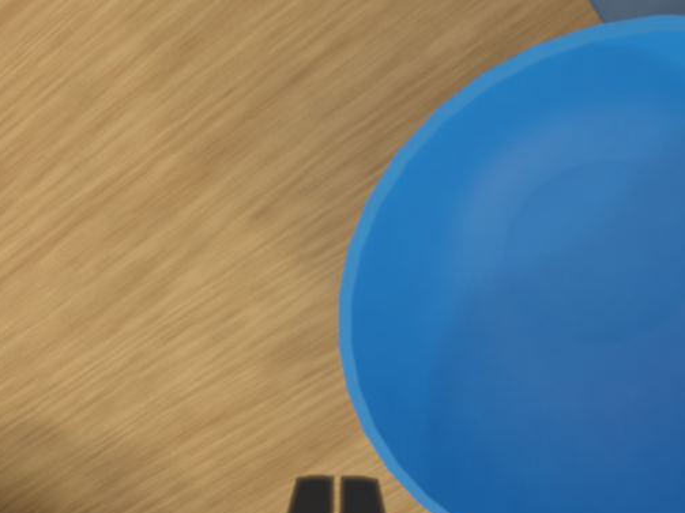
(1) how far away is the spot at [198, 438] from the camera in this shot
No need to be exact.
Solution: 0.27 m
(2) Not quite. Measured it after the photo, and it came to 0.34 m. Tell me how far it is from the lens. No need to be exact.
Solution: 0.34 m
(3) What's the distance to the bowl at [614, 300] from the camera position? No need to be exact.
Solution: 0.3 m
